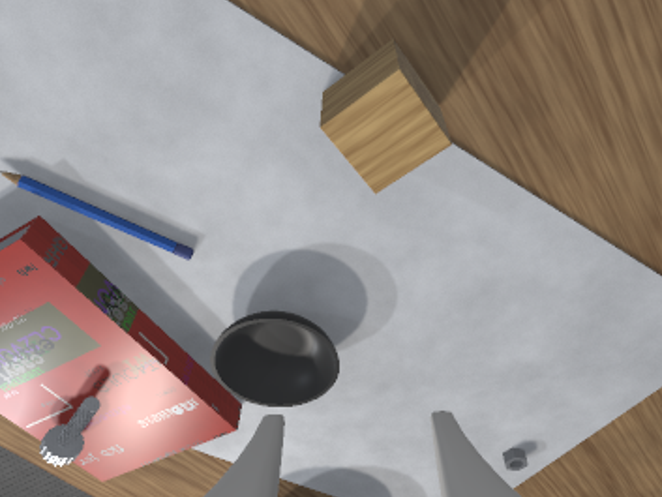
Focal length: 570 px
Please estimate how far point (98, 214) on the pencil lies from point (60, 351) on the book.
110 millimeters.
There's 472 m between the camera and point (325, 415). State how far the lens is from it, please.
About 472 millimeters, going by the photo. Is 472 m a typo?
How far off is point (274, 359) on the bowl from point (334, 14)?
245 millimeters.
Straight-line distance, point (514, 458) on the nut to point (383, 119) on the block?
352 millimeters.
